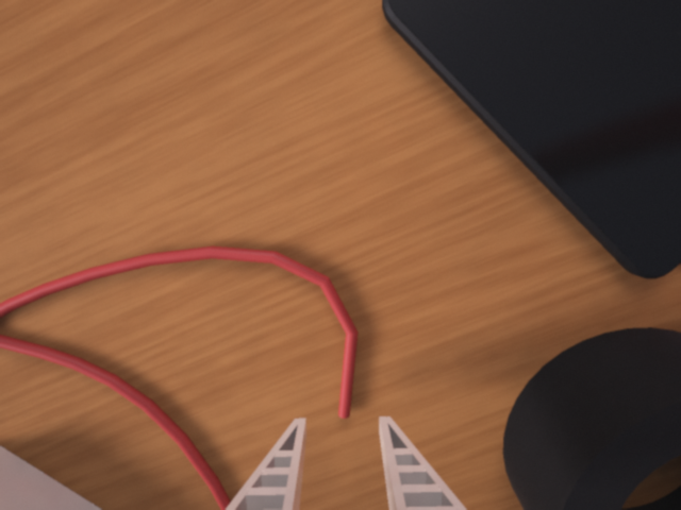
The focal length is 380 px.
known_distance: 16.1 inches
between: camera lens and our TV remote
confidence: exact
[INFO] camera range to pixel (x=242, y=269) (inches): 6.5
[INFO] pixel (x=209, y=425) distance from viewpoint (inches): 7.2
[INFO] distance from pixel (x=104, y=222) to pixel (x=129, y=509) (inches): 5.8
